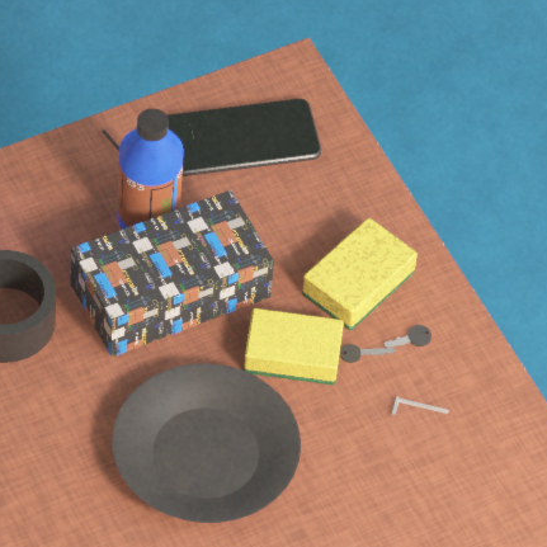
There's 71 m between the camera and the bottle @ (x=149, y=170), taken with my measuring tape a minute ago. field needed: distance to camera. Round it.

That 71 m doesn't fit this picture. I'd estimate 3.1 m.

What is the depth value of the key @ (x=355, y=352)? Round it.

Approximately 3.1 m.

